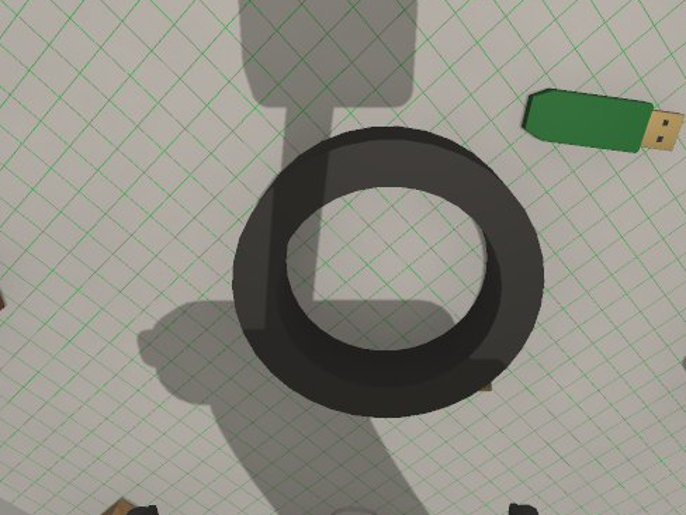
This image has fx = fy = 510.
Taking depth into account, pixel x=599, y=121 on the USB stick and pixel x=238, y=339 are 15.5 cm apart.
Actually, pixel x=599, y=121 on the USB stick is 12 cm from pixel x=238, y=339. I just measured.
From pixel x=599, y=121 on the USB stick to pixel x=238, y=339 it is 12 cm.
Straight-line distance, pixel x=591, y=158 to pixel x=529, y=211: 2.1 cm.
